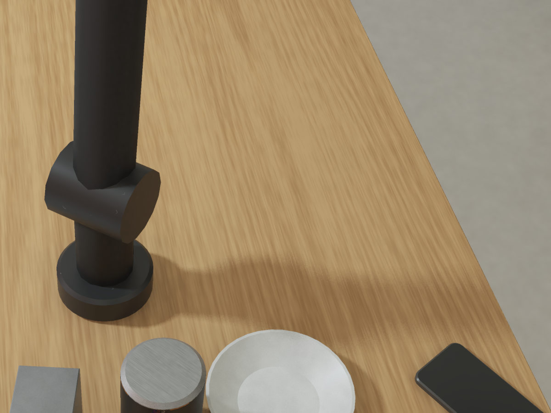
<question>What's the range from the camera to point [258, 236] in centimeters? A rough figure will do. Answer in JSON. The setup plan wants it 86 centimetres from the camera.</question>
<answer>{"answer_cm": 110}</answer>
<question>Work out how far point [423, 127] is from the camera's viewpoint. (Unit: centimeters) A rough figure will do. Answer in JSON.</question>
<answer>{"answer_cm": 271}</answer>
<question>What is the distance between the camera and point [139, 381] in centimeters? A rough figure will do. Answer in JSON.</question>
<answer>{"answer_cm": 83}</answer>
